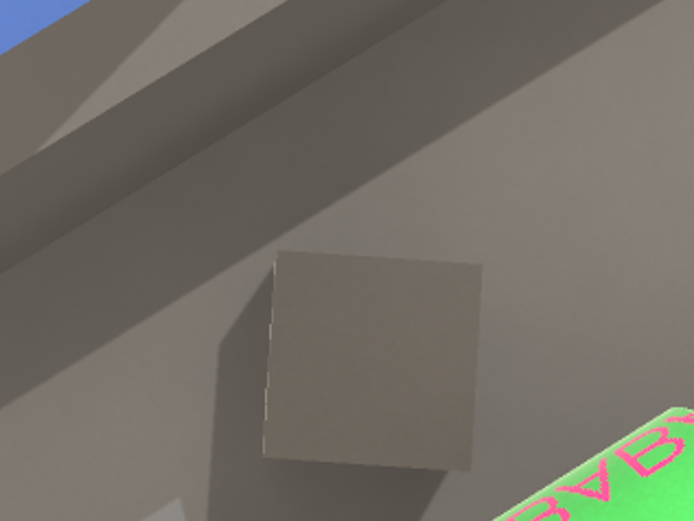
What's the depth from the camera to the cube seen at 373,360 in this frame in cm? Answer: Somewhere near 25 cm.
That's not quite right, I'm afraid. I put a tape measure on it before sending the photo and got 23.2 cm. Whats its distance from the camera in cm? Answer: 23.2 cm, as you mentioned.
